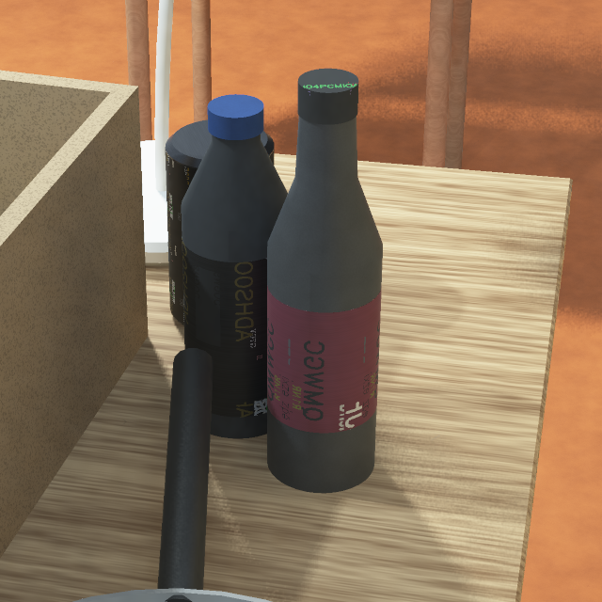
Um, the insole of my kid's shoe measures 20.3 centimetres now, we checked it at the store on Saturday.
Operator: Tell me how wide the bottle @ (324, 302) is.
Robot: Roughly 5.9 centimetres
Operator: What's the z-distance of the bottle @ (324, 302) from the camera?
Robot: Roughly 91.5 centimetres
